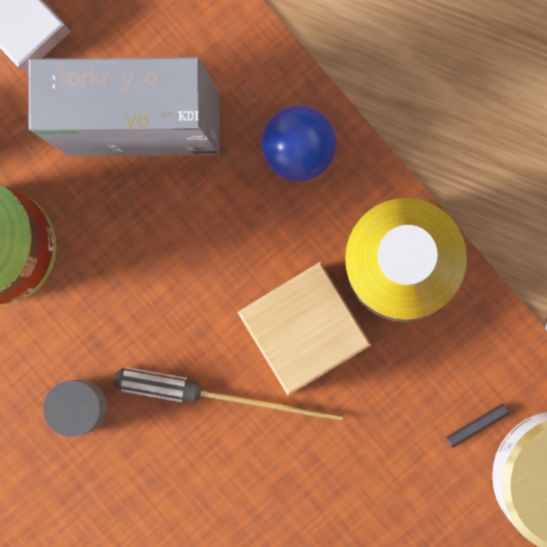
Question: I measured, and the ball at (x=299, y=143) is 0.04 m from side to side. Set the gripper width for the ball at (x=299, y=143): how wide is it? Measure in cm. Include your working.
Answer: Real size ≈ 4.0 cm, as given
So the width is 4.0 cm.
